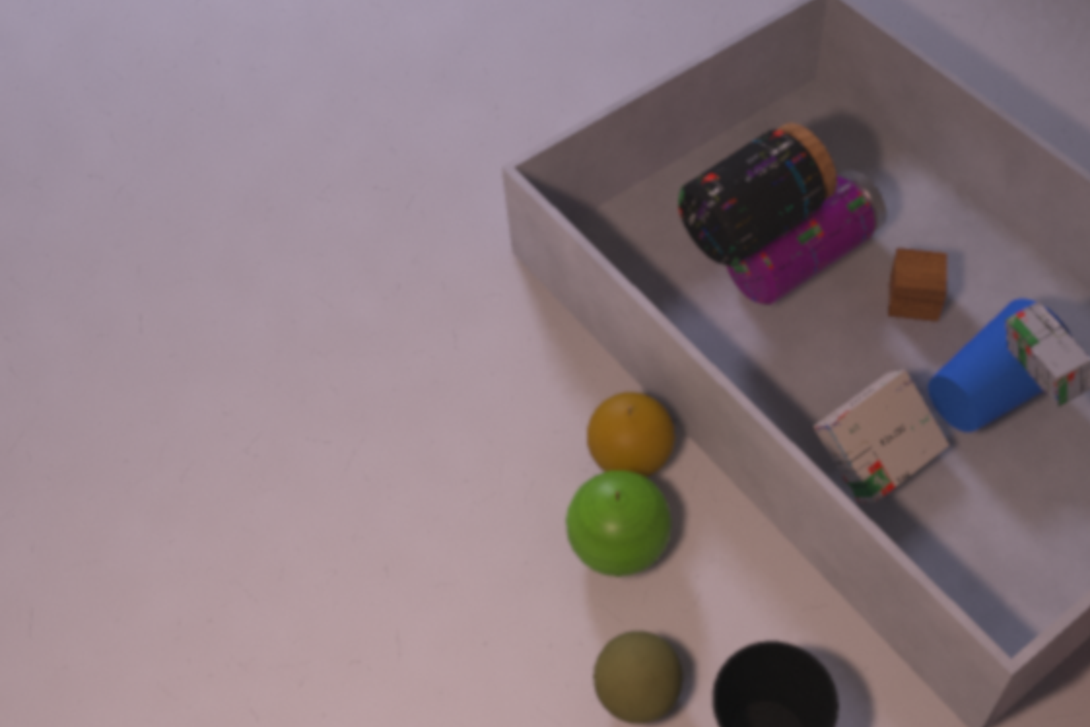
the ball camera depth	94.8 cm
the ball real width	6.3 cm
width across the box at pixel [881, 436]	9.2 cm
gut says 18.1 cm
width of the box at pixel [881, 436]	9.2 cm
